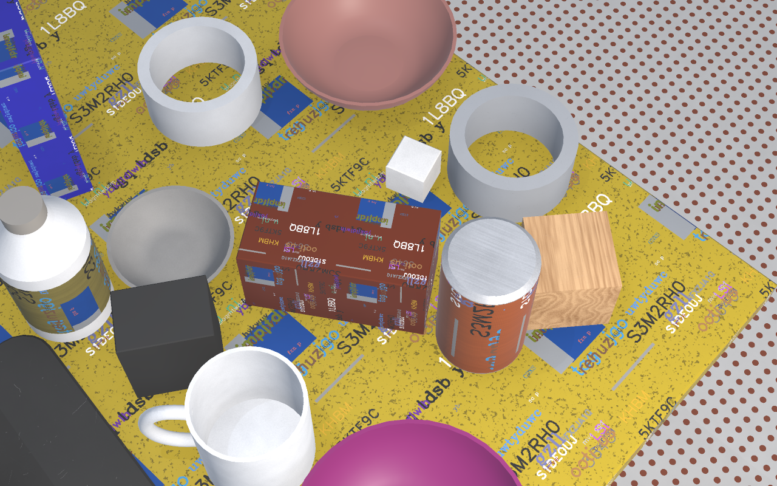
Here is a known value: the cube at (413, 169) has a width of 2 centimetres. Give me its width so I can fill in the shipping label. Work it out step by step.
Physical span = 2.0 cm, as given
No estimate is needed, so the answer is 2.0 cm.
